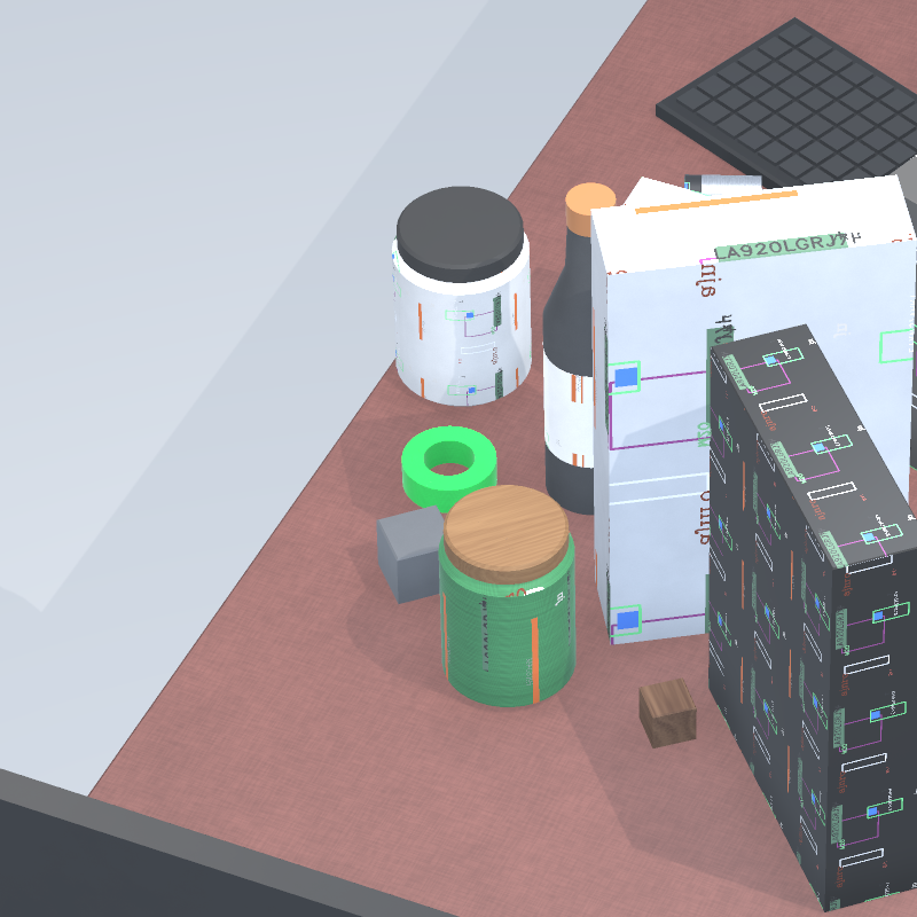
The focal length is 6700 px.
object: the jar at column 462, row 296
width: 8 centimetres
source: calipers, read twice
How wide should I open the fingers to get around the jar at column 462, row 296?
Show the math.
True size = 8.0 cm (from the question)
So the width is 8.0 cm.
